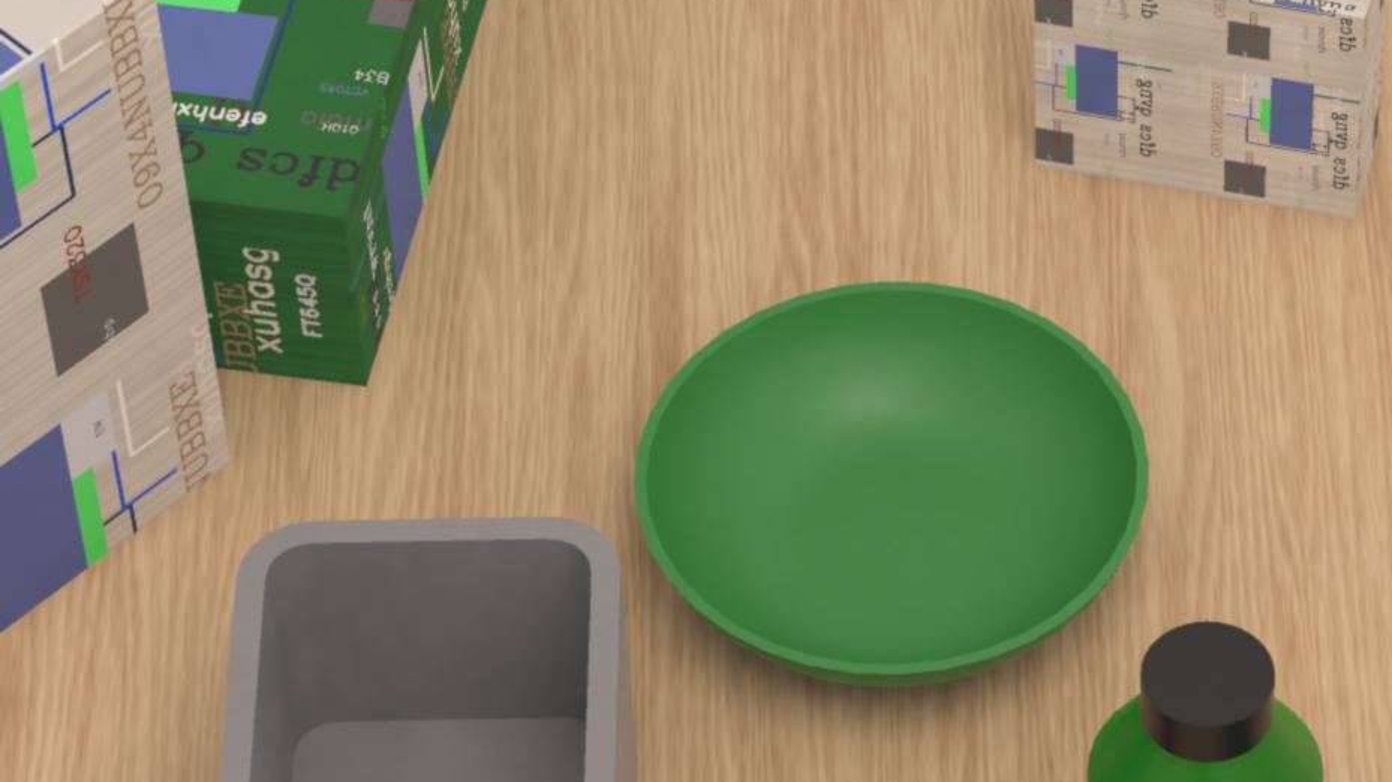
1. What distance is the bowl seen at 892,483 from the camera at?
1.58 m.
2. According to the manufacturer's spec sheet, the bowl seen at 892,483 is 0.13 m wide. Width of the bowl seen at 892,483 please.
0.13 m.
